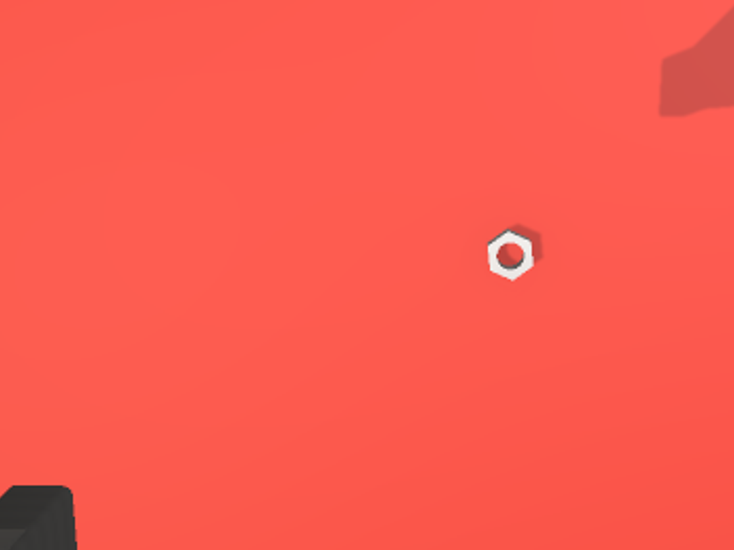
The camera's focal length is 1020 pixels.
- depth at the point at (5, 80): 31 cm
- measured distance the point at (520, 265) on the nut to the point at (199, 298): 10 cm
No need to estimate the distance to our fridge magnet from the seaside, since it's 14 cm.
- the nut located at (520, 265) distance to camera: 30 cm
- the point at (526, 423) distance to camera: 32 cm
